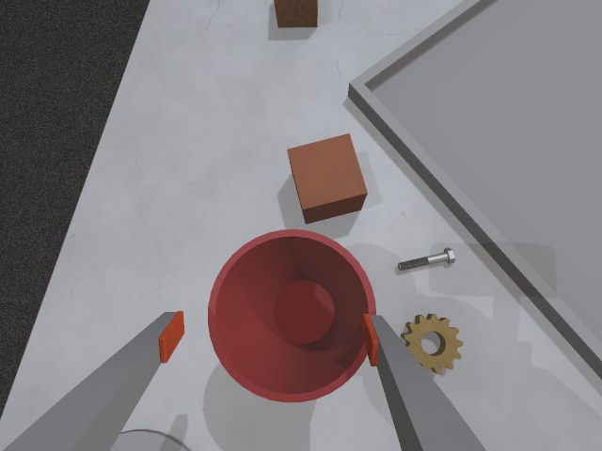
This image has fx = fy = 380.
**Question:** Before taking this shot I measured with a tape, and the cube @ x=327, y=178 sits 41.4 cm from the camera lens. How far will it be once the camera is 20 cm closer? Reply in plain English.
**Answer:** It works out to 21.4 cm.

